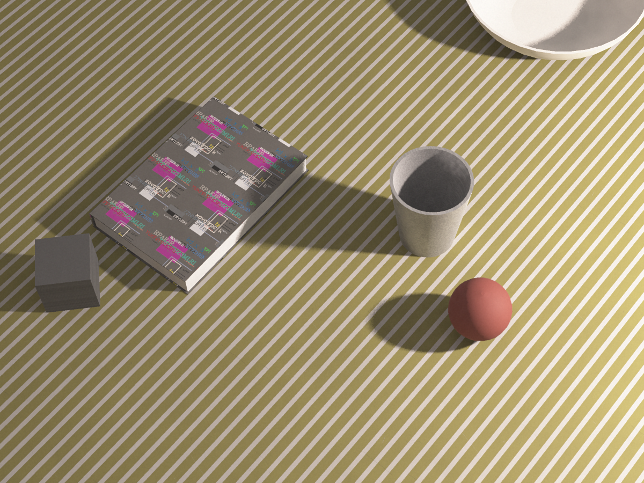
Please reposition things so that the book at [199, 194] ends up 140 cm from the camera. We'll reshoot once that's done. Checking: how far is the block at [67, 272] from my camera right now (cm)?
109.5 cm.
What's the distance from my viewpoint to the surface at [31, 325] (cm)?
112.3 cm.
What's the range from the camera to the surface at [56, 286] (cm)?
109.3 cm.
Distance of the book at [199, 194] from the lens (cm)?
116.8 cm.
